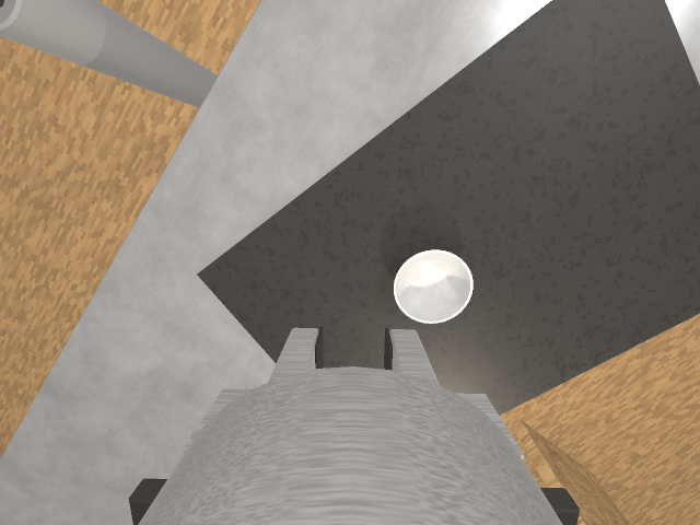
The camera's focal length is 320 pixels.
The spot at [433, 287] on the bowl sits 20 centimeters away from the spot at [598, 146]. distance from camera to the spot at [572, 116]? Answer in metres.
0.291 m

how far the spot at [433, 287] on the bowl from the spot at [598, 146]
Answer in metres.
0.2 m

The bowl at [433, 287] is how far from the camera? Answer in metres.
0.34 m

